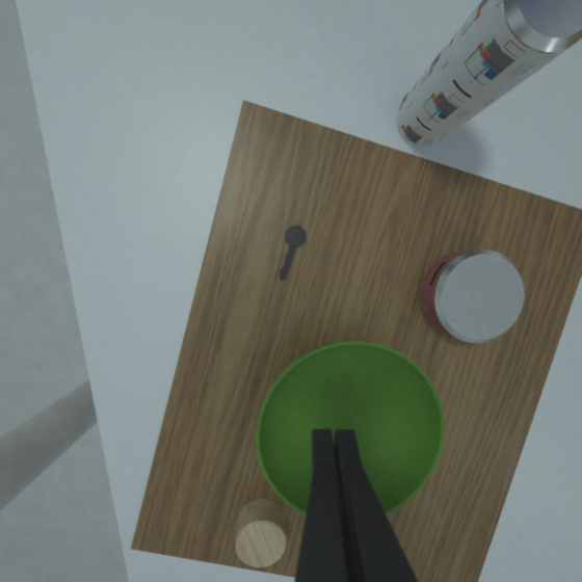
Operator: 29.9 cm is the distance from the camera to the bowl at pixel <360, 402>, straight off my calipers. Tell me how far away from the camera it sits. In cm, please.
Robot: 29.9
